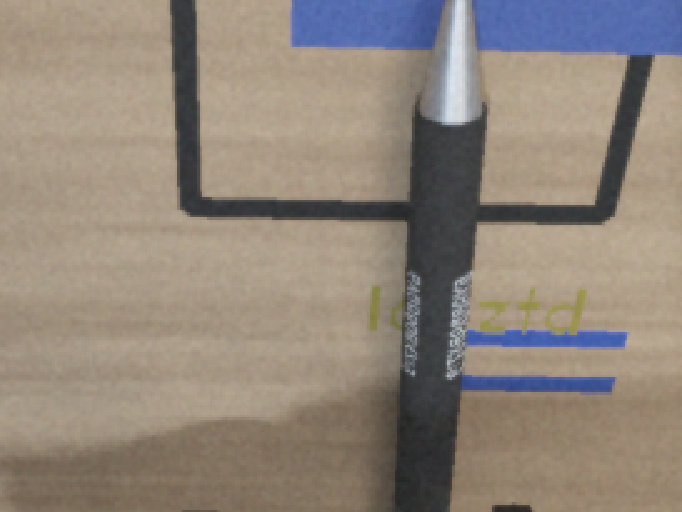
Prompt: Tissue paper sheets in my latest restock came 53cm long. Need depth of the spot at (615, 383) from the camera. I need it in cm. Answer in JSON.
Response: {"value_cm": 15.7}

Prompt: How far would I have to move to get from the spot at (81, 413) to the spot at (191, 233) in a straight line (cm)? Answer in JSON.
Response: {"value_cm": 3.6}

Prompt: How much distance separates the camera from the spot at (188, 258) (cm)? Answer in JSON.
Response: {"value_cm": 14.2}

